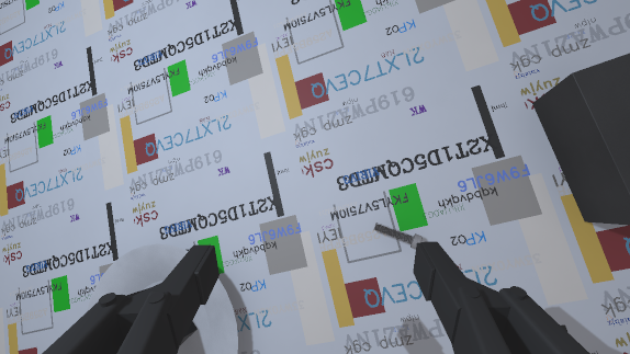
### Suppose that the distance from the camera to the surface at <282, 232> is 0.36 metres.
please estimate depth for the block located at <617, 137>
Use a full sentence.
The camera sees the block located at <617, 137> at a depth of 0.22 metres.

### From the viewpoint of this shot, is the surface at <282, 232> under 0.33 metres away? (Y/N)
N

